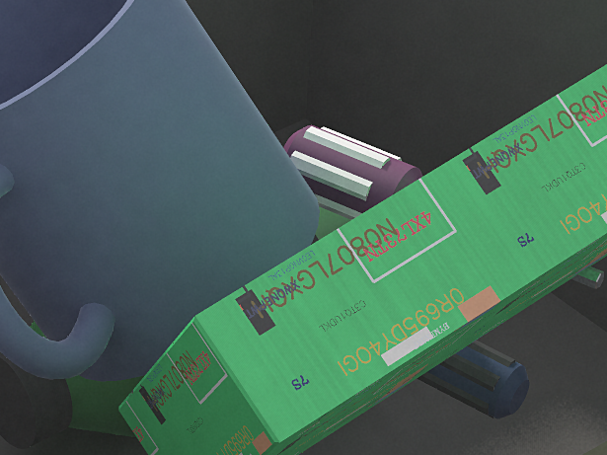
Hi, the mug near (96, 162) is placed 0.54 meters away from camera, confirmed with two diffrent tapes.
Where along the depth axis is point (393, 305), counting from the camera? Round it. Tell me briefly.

The camera is 0.5 meters from point (393, 305).

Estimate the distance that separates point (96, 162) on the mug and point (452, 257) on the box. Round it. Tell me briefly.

I get 0.07 meters.

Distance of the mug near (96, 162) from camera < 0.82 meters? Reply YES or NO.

YES

